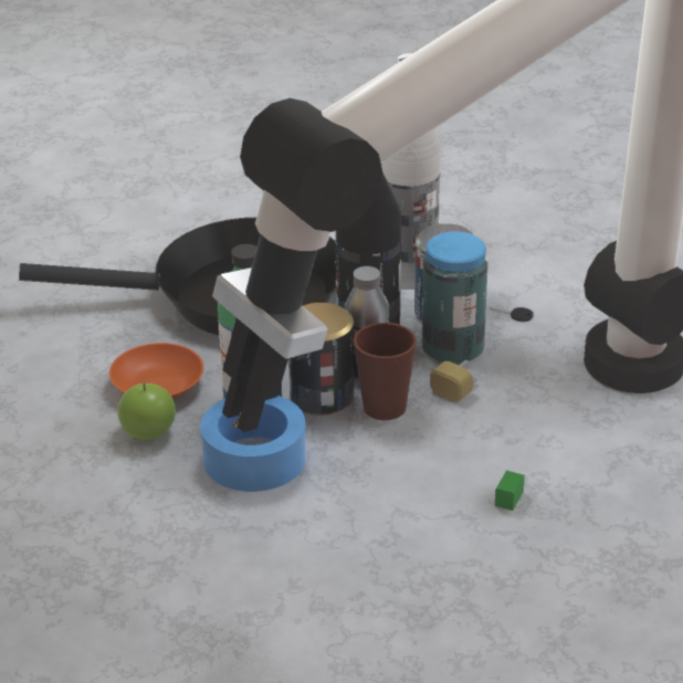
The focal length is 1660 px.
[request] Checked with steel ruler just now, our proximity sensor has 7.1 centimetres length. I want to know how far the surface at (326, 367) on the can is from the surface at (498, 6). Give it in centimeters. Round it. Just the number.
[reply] 48
